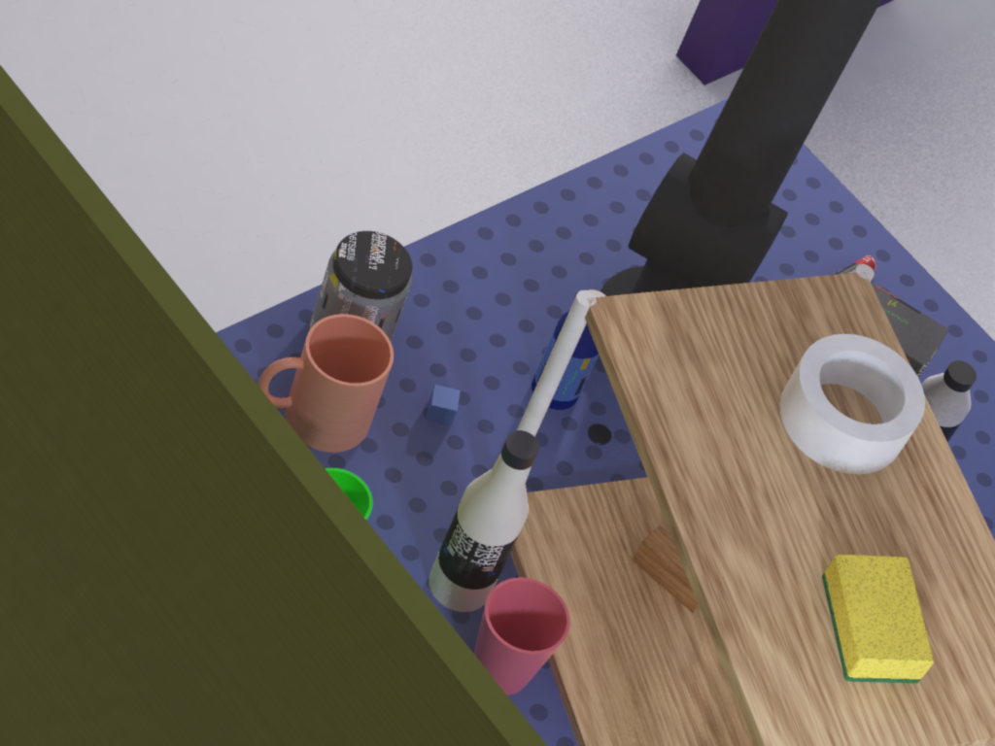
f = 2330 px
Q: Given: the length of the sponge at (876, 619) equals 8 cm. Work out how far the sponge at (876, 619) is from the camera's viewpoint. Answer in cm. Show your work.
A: Actual size ~ 8.0 cm (as stated)
Opposite edges: (863, 555), (891, 682)
Size in the image = sqrt((891 - 863)**2 + (682 - 555)**2) = 130 px
Depth = focal length * actual size / size in the image = 2330 * 8.0 / 130 = 143.4 cm
